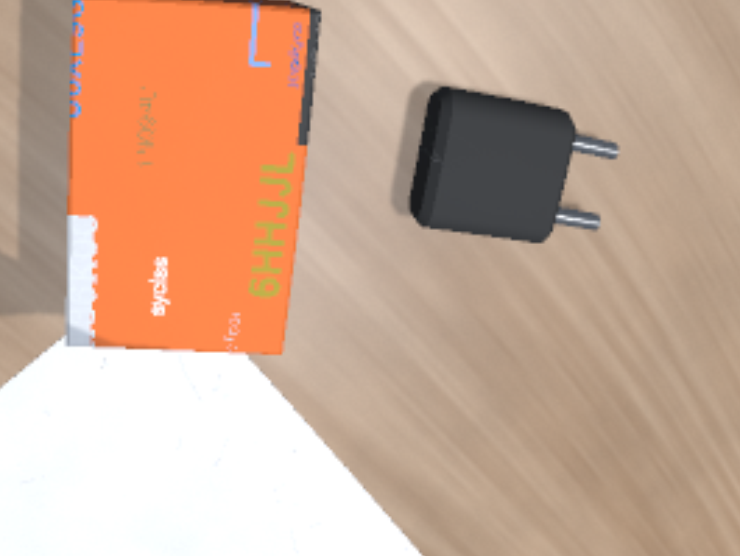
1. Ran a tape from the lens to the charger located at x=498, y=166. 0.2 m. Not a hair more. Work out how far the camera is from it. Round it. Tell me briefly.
The z-distance from the camera to the charger located at x=498, y=166 is 0.2 m.
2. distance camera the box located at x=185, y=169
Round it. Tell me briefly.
The depth of the box located at x=185, y=169 is 0.16 m.
